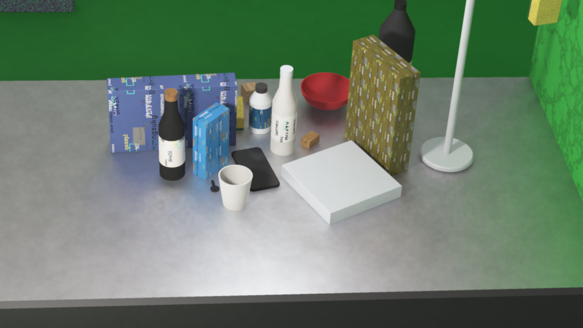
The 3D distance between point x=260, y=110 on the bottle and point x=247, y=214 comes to 0.32 meters.
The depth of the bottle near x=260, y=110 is 2.96 meters.
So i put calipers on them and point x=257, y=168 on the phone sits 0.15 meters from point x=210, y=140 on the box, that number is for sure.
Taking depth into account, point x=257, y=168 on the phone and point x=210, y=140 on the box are 0.15 meters apart.
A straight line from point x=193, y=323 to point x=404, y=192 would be 0.76 meters long.
